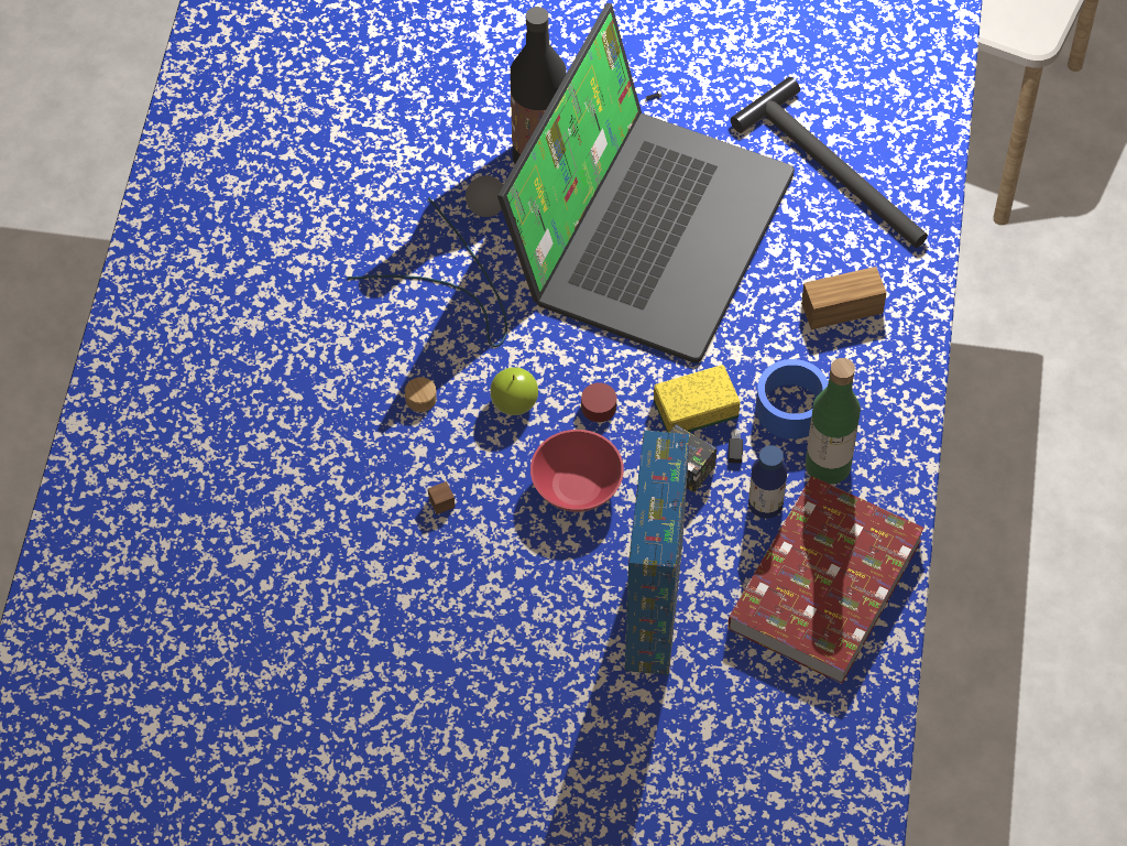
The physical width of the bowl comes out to 0.11 m.
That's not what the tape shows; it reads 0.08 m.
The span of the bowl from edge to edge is 0.08 m.
